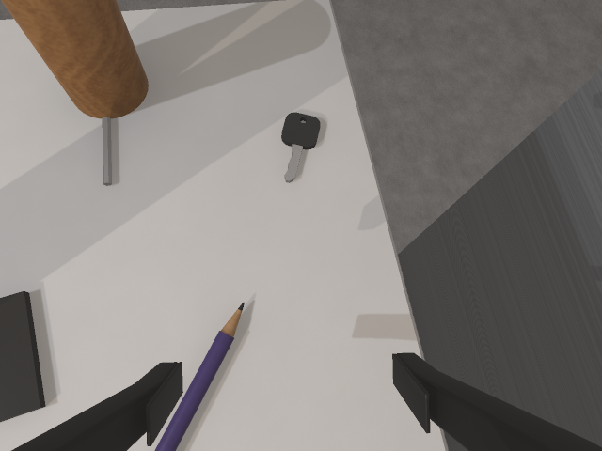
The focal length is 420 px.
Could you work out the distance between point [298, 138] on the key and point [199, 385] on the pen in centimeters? 13.5 cm.
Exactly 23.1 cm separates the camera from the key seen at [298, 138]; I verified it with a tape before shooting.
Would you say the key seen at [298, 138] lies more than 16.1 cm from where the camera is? Yes.
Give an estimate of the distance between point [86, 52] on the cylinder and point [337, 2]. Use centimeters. 138 cm.
